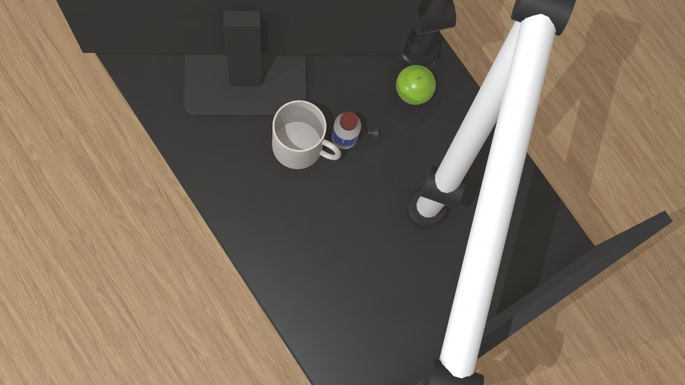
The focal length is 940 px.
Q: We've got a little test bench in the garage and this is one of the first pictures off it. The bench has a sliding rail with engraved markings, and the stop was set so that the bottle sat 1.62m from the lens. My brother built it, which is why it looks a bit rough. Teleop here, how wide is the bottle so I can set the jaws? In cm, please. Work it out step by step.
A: Distance from the camera ~ 162.0 cm (given)
Endpoints: (333, 127), (359, 133)
Apparent size = sqrt((359 - 333)**2 + (133 - 127)**2) = 27 px
Real size = distance from the camera * apparent size / focal length = 162.0 * 27 / 940 = 4.7 cm
